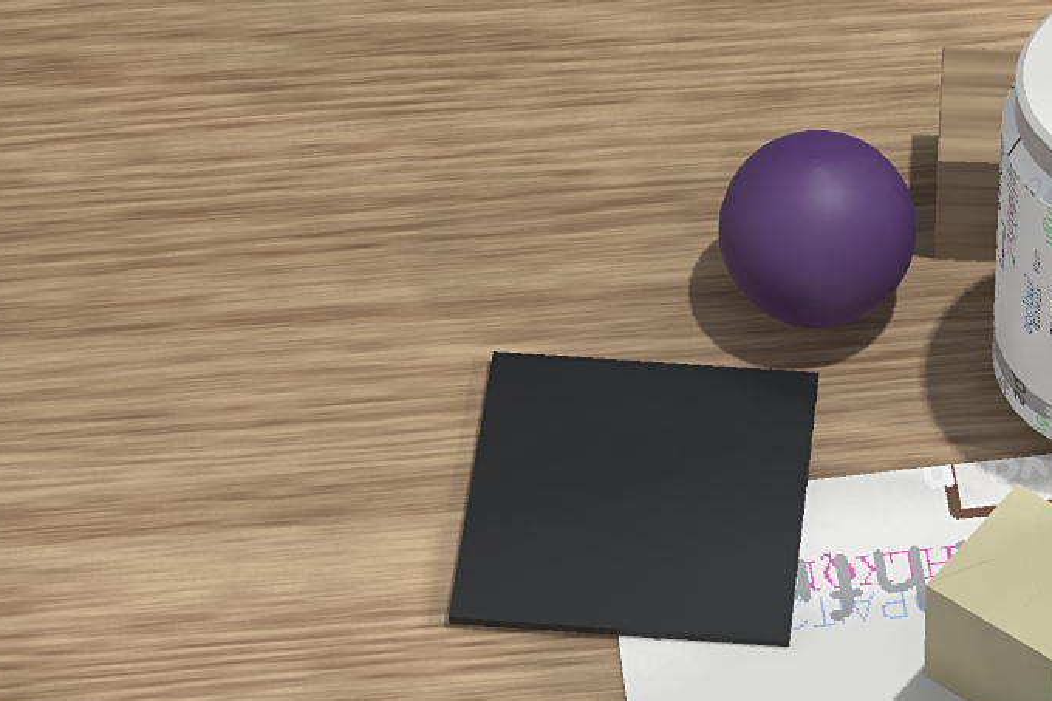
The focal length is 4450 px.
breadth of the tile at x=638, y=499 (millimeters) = 94
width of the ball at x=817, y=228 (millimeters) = 55
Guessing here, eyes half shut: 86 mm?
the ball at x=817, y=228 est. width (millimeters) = 55
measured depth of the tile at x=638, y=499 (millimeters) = 1248
